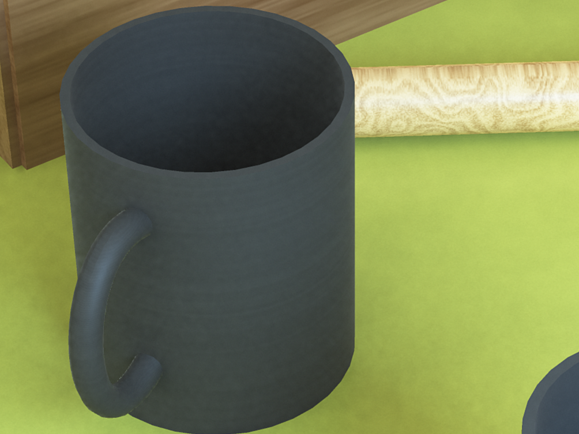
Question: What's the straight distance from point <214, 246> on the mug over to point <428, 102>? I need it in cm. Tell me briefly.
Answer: approx 17 centimeters

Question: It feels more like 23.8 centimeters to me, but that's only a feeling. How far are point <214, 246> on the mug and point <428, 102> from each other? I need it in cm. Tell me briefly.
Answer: It comes to 17 centimeters.

